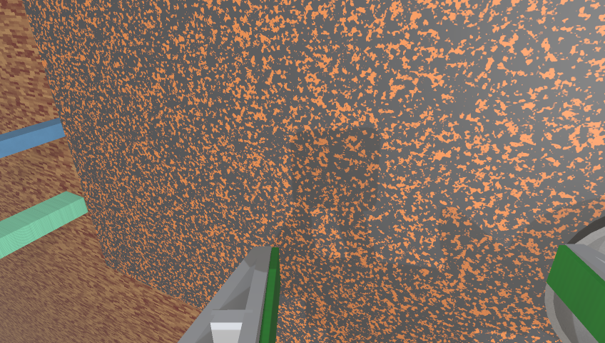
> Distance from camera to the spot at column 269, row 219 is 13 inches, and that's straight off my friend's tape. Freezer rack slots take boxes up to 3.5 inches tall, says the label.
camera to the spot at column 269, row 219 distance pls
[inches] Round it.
13 inches
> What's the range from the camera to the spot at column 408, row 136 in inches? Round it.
9 inches
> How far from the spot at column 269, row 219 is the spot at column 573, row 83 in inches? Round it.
9 inches
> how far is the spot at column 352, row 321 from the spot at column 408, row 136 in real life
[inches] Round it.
8 inches
